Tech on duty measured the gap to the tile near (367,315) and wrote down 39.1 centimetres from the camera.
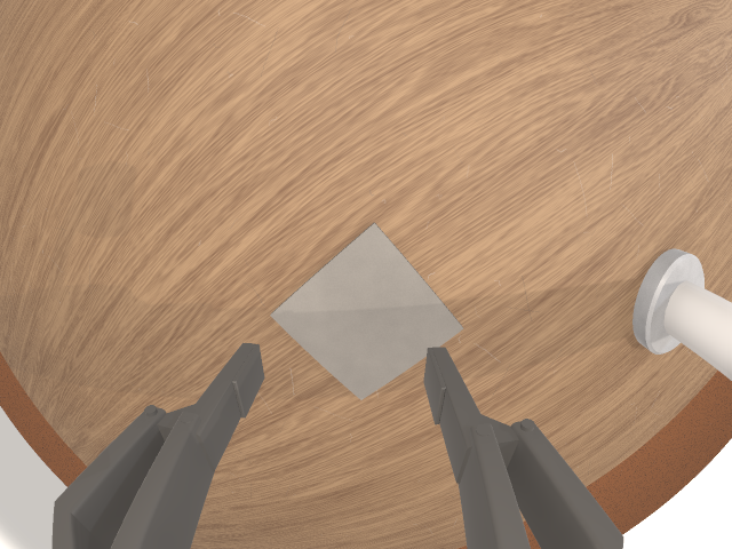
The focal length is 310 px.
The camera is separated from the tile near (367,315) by 39.1 centimetres.
